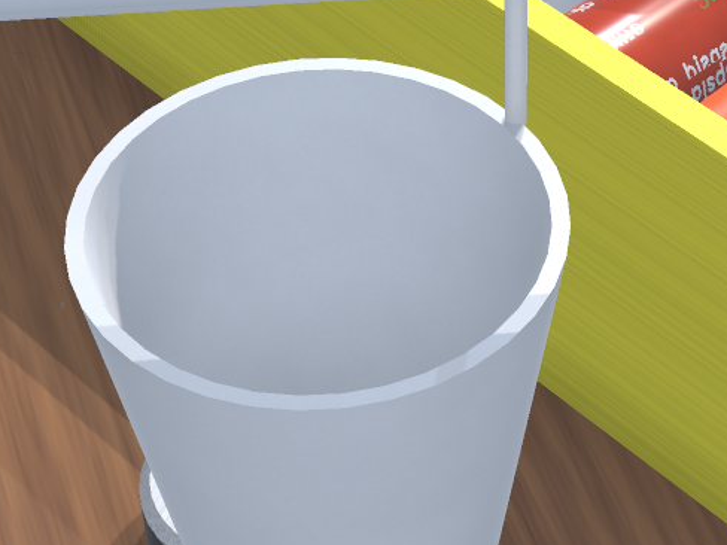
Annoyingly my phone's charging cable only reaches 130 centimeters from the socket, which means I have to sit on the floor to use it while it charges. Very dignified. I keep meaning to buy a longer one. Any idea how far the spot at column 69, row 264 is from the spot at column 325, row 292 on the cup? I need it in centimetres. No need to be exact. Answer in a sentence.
Measured point to point, the spot at column 325, row 292 on the cup and the spot at column 69, row 264 are 7 centimeters apart.

